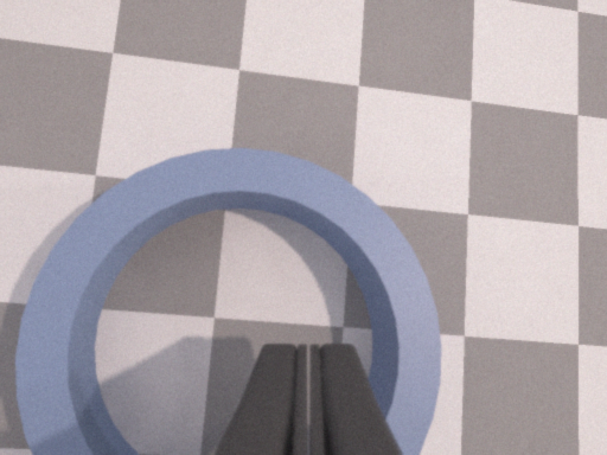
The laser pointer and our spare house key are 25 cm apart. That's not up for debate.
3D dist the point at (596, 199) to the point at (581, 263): 2.2 cm.
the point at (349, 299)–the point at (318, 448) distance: 7.6 cm.
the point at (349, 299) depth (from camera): 15 cm.
